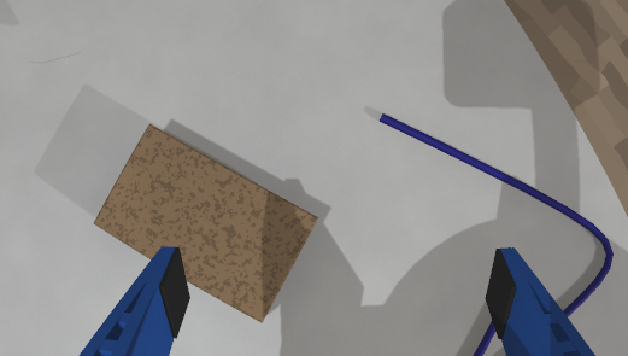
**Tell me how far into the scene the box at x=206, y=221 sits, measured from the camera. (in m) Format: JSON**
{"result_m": 0.199}

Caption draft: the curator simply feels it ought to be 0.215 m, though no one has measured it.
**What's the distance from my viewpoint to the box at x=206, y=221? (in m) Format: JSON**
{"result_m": 0.199}

